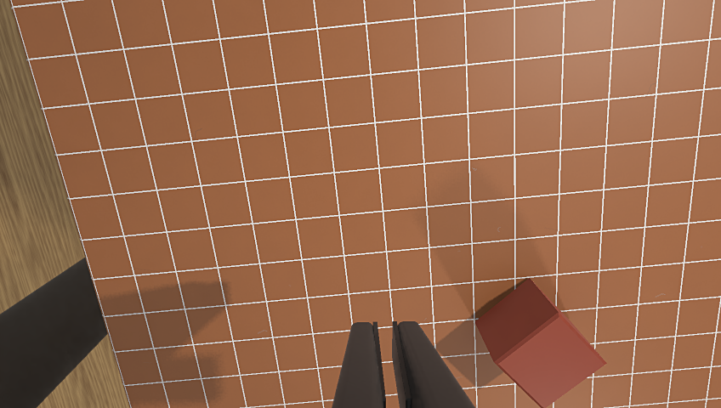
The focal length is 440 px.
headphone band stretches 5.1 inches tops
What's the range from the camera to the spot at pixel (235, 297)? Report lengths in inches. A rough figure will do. 8 inches
